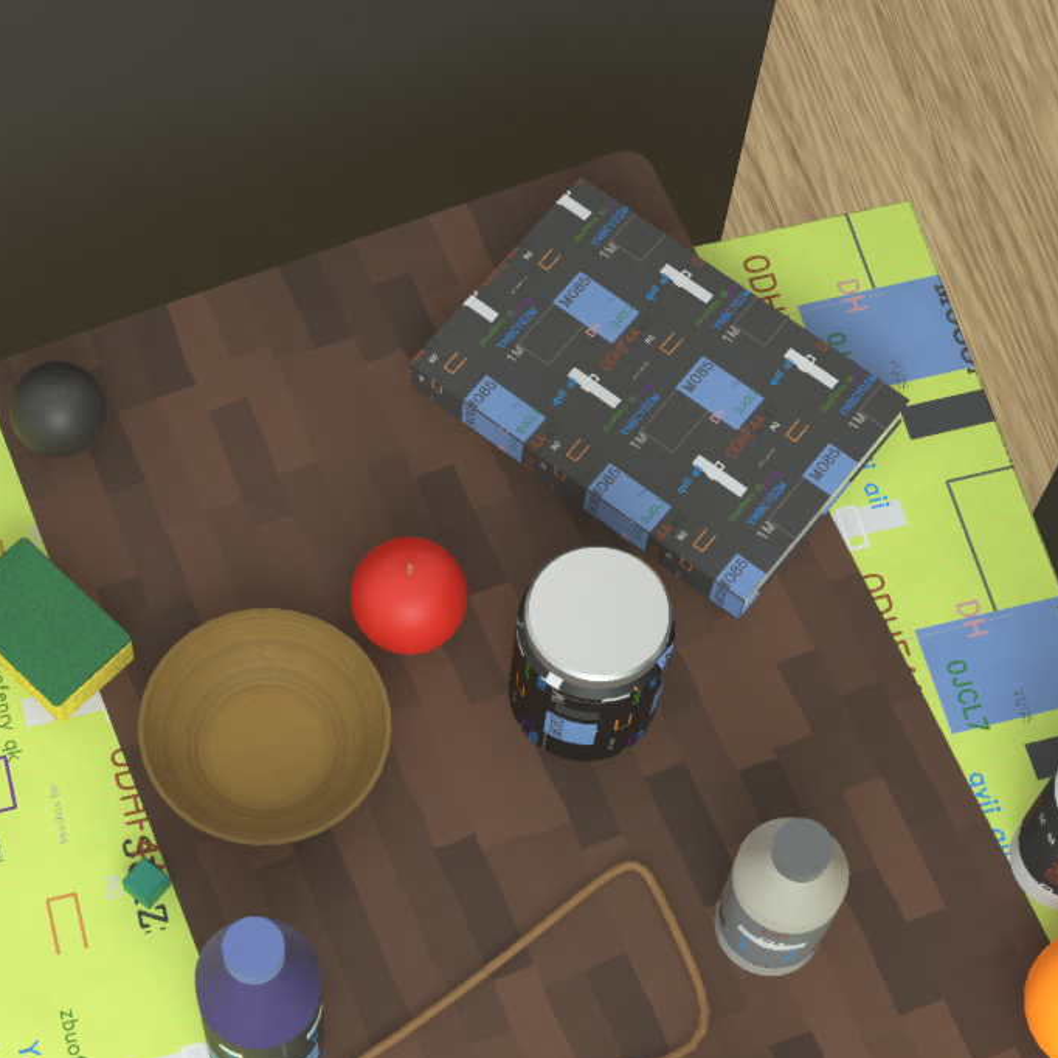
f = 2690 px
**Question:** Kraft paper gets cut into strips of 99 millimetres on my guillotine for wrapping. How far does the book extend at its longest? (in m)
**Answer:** 0.25 m

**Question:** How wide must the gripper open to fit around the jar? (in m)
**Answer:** 0.08 m

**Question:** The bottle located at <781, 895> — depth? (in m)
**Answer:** 1.38 m

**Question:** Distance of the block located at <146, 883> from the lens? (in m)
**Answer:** 1.47 m

